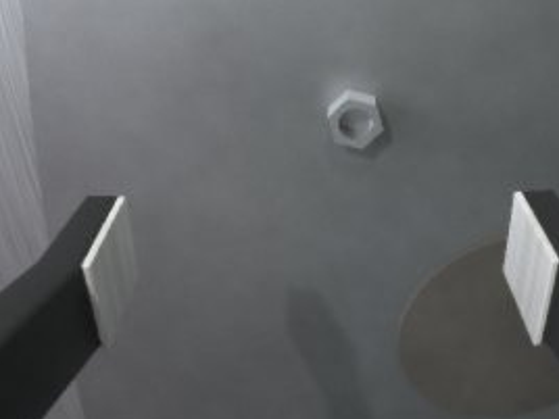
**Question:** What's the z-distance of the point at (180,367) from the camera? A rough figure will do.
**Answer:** 29 centimeters.

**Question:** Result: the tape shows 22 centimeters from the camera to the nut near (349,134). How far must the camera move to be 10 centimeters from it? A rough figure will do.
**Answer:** 12 centimeters.

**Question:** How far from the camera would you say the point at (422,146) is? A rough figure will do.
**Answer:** 23 centimeters.

